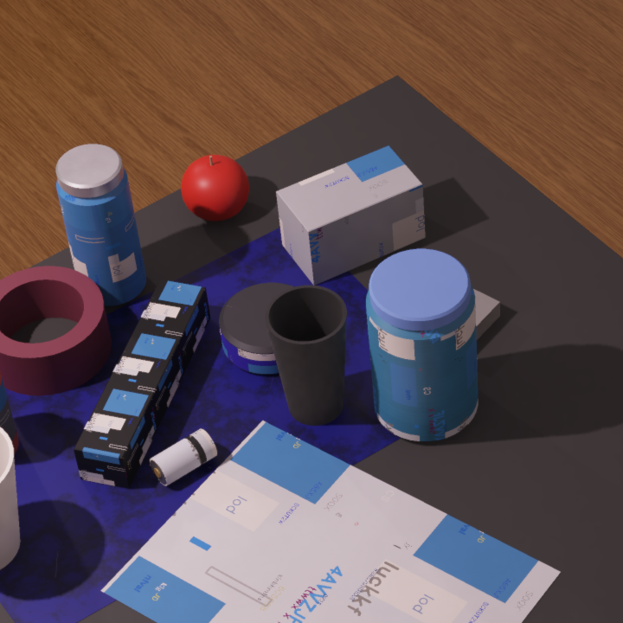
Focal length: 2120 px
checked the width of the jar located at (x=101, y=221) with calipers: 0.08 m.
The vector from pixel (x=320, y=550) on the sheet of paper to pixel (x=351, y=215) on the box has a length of 0.45 m.
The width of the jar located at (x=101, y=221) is 0.08 m.
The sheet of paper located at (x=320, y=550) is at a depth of 2.32 m.
